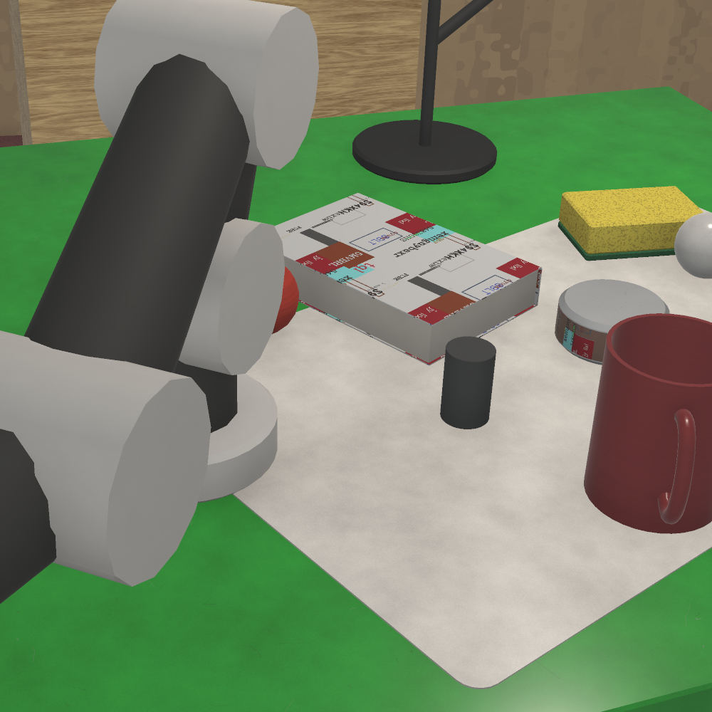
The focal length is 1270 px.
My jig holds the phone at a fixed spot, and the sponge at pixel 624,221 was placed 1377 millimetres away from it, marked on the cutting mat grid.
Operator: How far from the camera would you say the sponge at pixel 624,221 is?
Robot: 1377 millimetres
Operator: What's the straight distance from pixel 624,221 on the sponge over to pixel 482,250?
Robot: approx. 183 millimetres
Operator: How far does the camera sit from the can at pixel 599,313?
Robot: approx. 1195 millimetres
